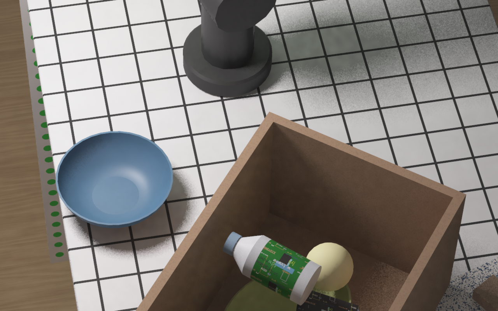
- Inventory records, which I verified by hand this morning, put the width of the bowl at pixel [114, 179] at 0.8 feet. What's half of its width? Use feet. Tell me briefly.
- That would be 0.4 feet.
